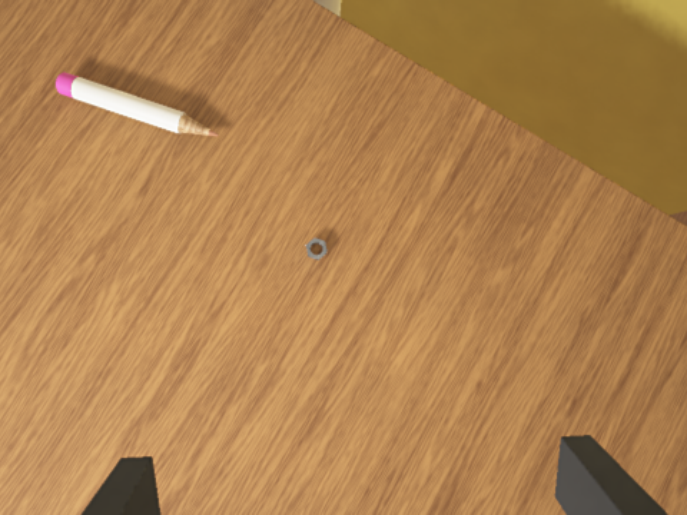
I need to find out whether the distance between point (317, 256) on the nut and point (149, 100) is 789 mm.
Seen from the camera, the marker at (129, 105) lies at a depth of 381 mm.
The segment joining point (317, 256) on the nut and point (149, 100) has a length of 195 mm.
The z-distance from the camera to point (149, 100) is 400 mm.
